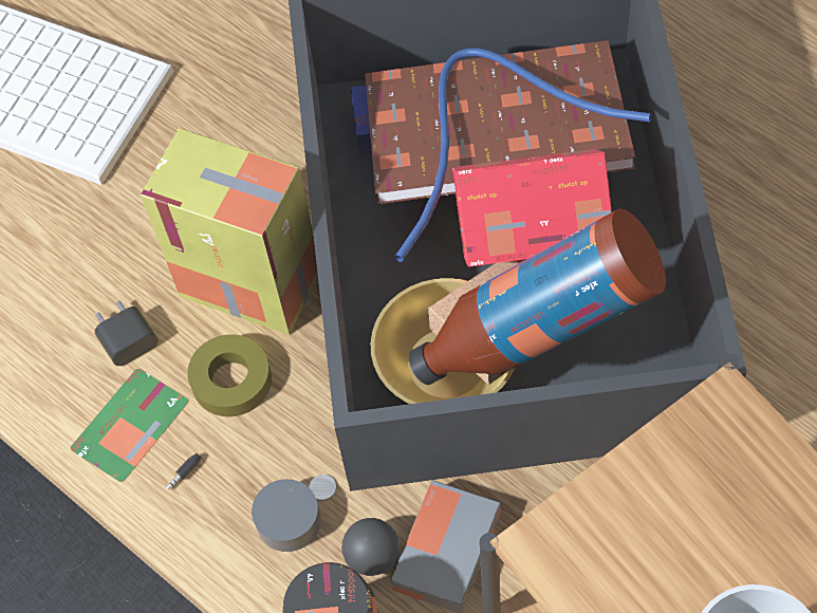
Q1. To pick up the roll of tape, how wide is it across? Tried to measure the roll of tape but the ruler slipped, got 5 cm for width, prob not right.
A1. about 6.4 cm

